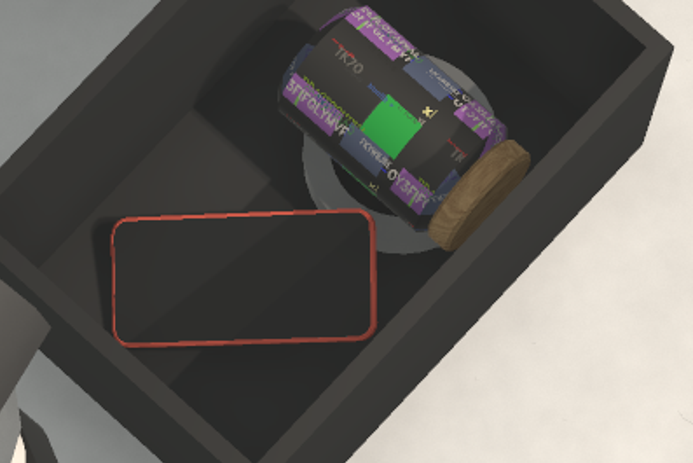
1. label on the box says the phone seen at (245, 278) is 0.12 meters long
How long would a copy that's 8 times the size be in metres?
0.96
